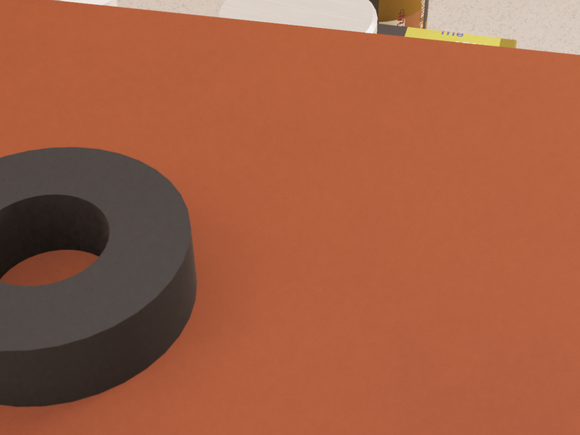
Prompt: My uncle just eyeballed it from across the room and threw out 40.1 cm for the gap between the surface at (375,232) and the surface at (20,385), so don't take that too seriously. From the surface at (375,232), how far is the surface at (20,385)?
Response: Straight line: 9.9 cm.

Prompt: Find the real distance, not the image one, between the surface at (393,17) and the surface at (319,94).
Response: It comes to 30.8 cm.

